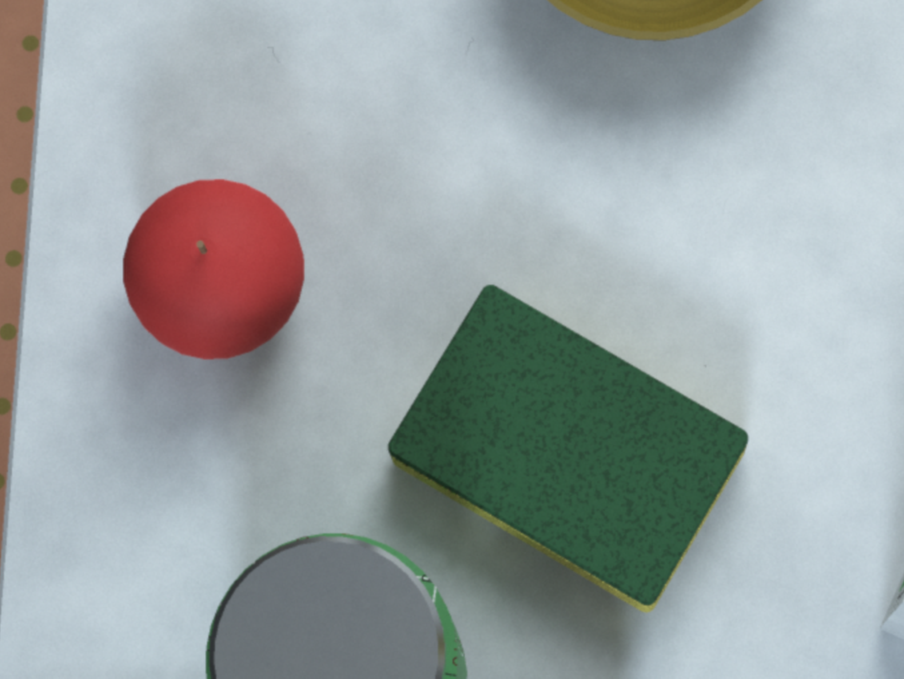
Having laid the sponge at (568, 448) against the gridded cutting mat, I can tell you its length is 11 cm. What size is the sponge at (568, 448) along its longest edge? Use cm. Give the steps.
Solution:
Actual span ≈ 11.0 cm, as given
Answer: 11.0 cm
